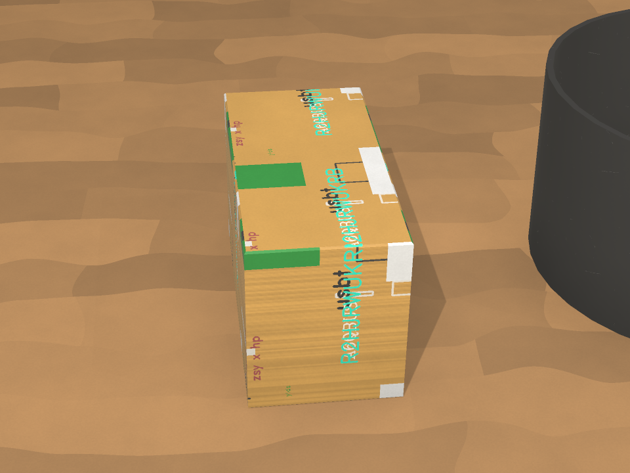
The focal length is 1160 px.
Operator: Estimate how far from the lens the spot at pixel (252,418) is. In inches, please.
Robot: 18.5 inches
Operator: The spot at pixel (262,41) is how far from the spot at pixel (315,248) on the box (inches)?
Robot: 14.5 inches
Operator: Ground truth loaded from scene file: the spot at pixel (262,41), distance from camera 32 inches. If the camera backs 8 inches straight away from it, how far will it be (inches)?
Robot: 40 inches
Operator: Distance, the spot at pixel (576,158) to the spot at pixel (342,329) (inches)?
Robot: 5.4 inches
